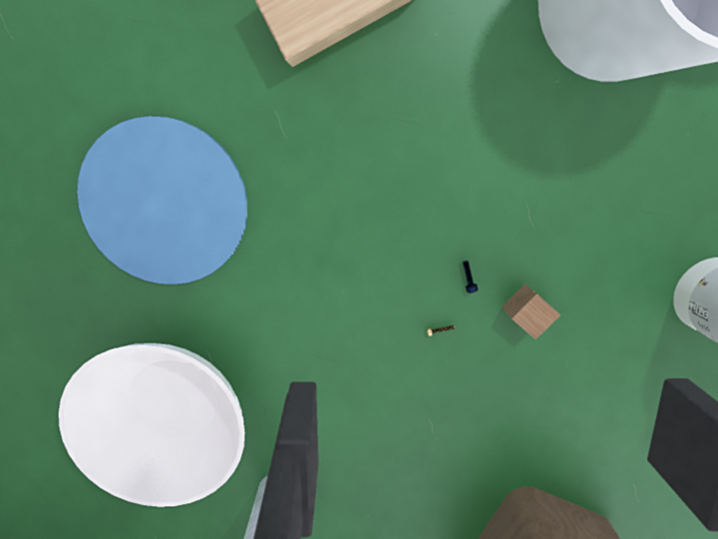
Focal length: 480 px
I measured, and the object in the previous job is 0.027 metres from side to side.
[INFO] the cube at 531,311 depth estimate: 0.295 metres
